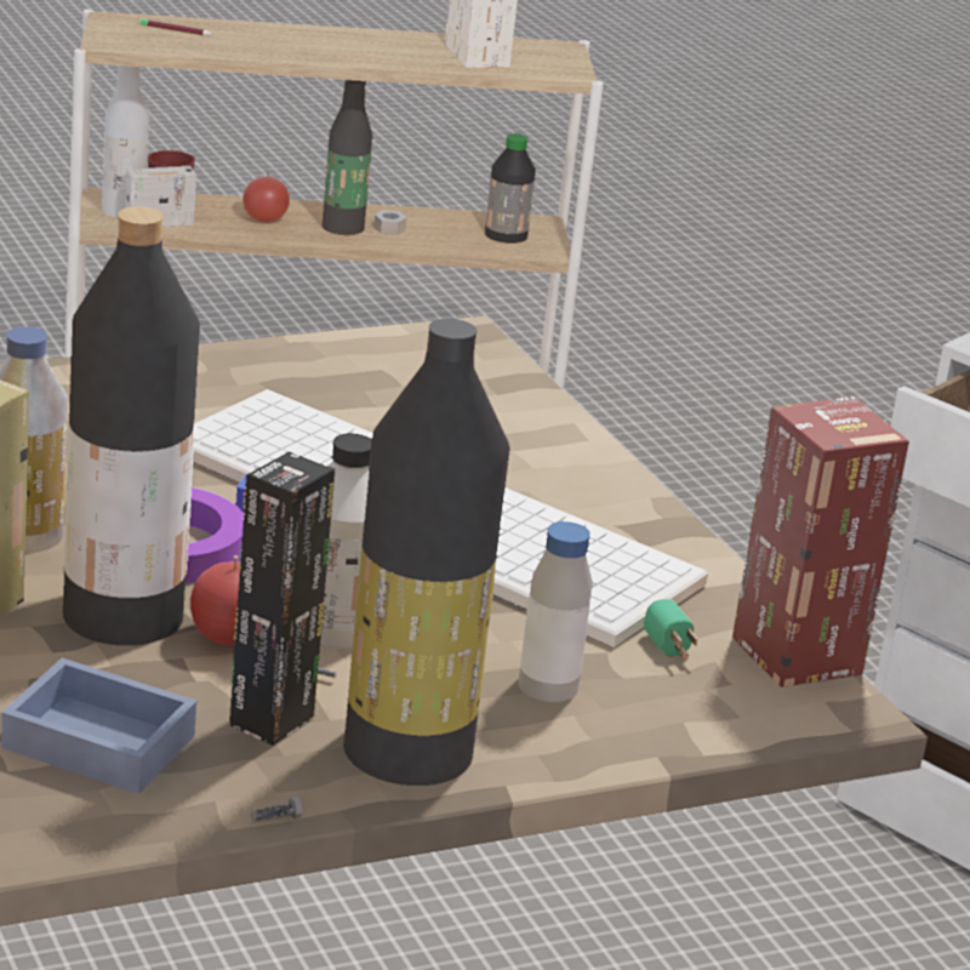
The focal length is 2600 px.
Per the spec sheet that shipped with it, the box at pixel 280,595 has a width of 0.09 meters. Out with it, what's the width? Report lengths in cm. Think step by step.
True size = 9.0 cm (your figure)
So the width is 9.0 cm.
